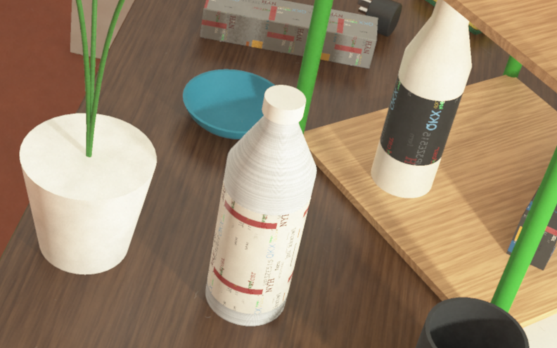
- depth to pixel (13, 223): 190.9 cm
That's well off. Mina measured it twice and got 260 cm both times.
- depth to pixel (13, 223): 260 cm
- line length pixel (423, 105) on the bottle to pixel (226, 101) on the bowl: 32.1 cm
